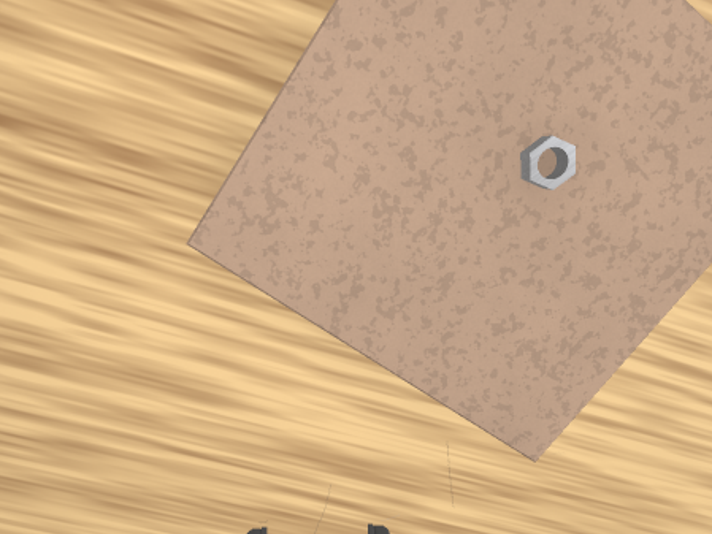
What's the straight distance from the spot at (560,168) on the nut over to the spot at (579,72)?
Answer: approx. 2.6 centimetres
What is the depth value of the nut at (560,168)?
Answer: approx. 15.2 centimetres
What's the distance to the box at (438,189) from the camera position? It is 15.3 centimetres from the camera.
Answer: 15.3 centimetres
